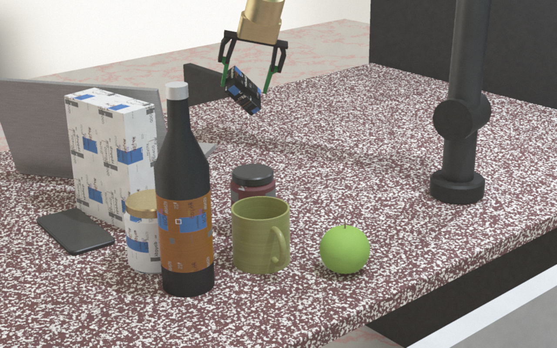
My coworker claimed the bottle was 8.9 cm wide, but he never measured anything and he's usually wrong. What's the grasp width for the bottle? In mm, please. about 74mm
